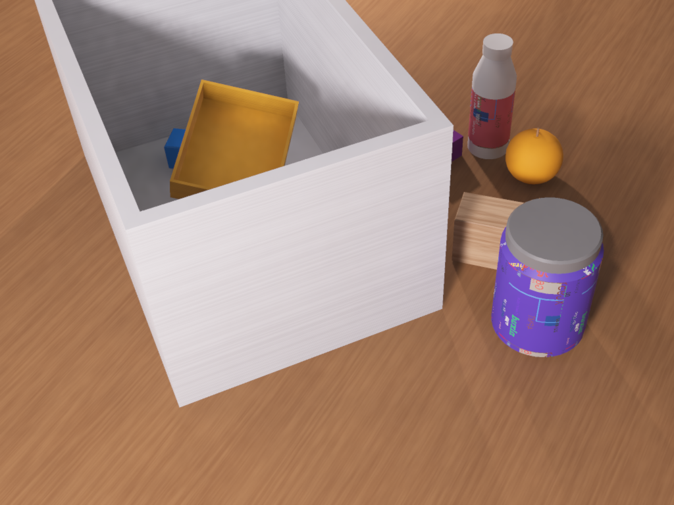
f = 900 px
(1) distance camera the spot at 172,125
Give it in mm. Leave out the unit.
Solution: 1041
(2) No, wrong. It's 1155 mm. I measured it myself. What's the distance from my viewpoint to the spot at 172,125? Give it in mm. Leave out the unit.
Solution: 1155
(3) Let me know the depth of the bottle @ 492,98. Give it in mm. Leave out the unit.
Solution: 1044
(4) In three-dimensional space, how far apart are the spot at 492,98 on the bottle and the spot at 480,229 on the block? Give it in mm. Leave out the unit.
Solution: 185
